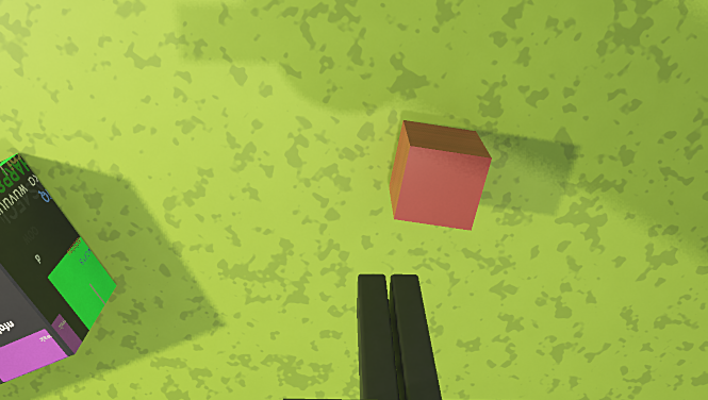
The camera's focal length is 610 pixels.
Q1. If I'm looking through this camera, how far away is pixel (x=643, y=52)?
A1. About 9 inches from the camera.

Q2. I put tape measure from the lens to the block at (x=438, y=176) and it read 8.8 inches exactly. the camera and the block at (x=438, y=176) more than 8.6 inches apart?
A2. yes

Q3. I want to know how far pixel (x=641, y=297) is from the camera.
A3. Depth: 11.1 inches.

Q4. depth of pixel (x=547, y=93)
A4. The depth is 9.5 inches.

